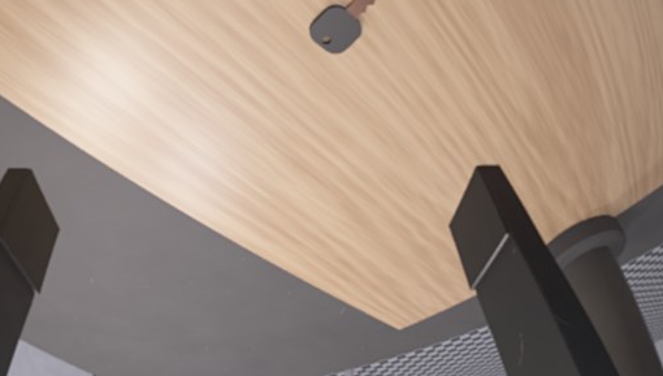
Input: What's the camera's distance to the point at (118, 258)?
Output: 30 centimeters
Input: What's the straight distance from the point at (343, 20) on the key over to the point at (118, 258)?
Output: 23.5 centimeters
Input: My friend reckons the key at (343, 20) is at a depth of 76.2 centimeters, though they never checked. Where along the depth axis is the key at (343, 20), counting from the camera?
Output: 18.5 centimeters
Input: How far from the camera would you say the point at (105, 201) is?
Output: 25.4 centimeters
